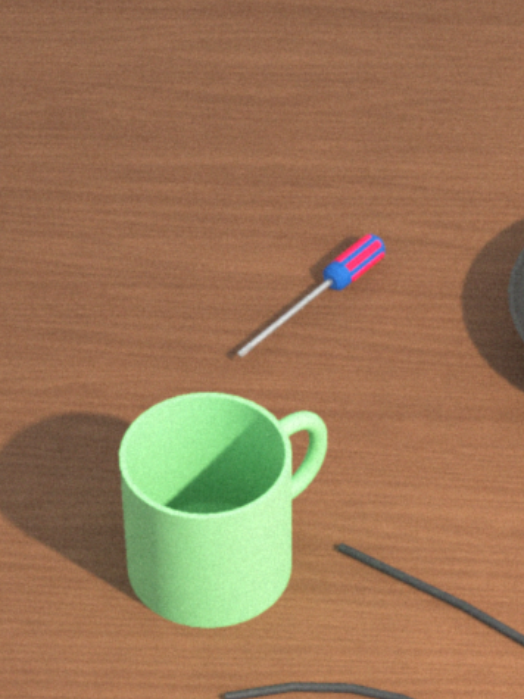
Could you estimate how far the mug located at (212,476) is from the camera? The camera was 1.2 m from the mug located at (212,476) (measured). 1.2 m.
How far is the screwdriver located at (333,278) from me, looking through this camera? 1.31 m.
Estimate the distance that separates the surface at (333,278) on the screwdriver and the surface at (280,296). 0.03 m.
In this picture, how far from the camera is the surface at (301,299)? 1.32 m.
